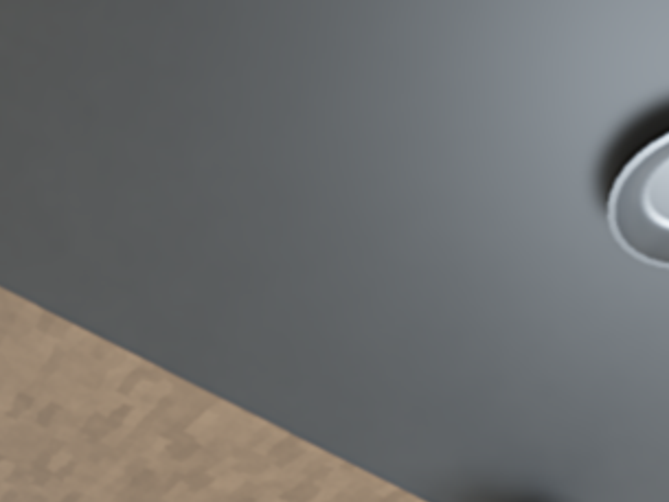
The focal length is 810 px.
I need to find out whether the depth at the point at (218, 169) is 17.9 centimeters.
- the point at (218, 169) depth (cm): 40
